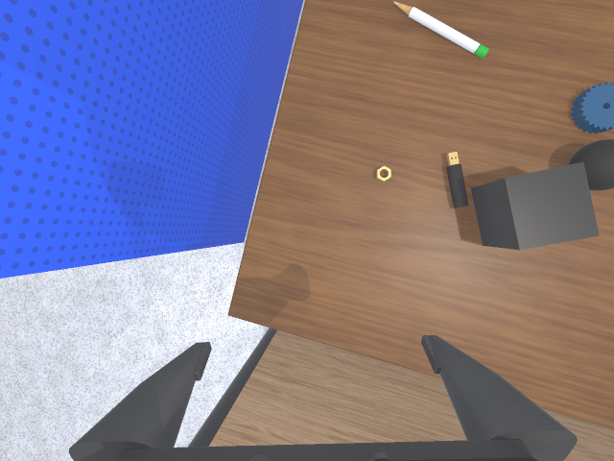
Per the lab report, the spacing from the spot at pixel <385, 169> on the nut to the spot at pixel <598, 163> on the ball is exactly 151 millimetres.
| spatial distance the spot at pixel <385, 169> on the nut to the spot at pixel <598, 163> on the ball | 151 millimetres |
